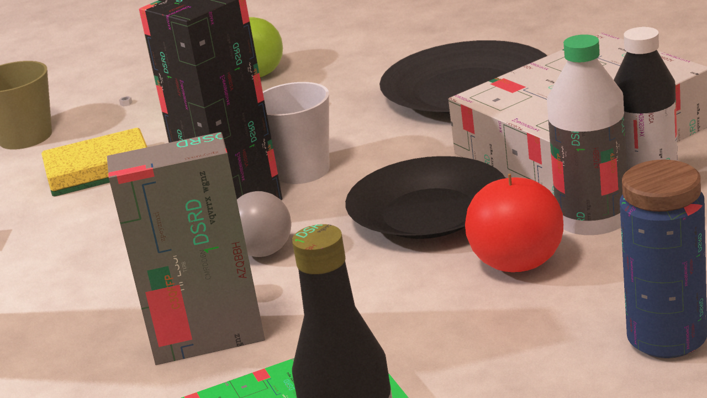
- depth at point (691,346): 105 cm.
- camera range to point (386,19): 177 cm.
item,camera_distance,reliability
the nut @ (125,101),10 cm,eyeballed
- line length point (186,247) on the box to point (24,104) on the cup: 52 cm.
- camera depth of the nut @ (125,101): 164 cm.
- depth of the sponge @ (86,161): 146 cm.
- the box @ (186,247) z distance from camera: 110 cm.
